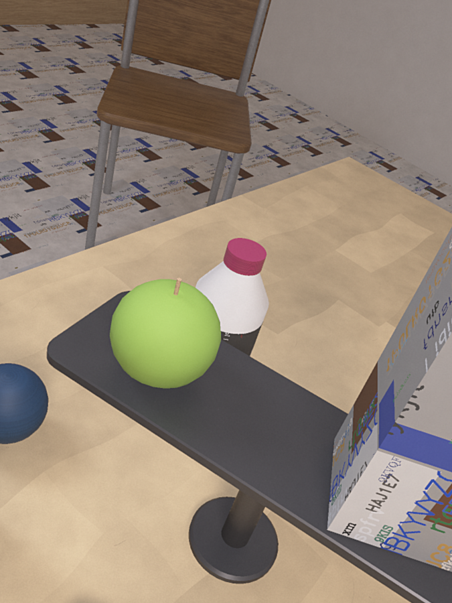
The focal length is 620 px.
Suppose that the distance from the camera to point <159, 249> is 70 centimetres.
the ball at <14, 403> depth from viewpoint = 42 centimetres
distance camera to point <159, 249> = 70 centimetres
